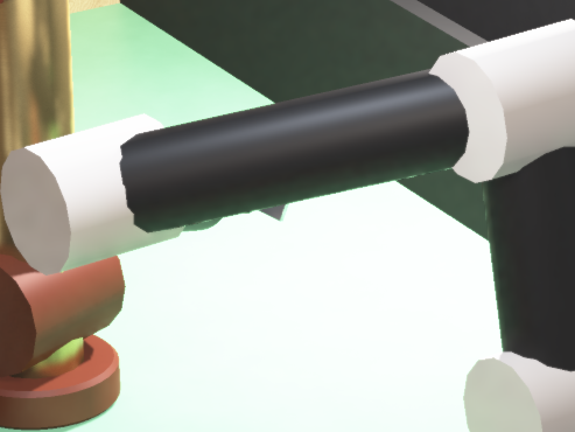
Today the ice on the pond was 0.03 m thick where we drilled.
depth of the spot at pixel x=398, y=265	4.02 m
